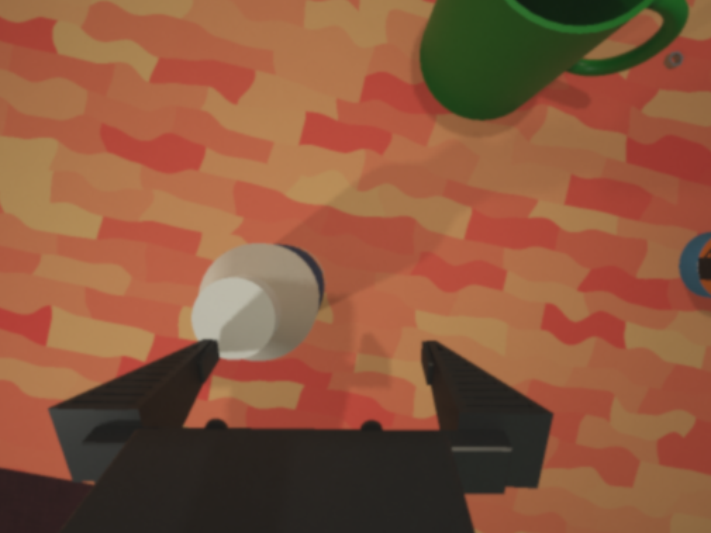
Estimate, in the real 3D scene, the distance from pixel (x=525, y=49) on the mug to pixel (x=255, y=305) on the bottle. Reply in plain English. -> I'd say 16.9 cm.
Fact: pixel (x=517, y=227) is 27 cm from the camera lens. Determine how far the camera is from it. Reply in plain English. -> It's 27 cm away.
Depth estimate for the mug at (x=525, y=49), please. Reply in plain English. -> It's 17.4 cm away.
